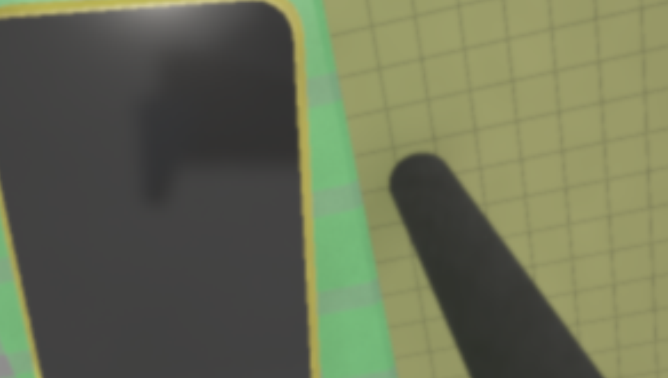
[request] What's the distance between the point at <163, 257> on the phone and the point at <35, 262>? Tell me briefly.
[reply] Just about 2.9 cm.
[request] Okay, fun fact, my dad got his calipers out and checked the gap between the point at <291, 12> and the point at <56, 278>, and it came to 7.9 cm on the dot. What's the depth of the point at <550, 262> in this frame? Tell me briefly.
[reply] The camera is 105 cm from the point at <550, 262>.
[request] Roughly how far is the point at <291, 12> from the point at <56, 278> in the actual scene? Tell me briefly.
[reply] I get 7.9 cm.
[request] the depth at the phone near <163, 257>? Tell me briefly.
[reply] It's 15 cm away.
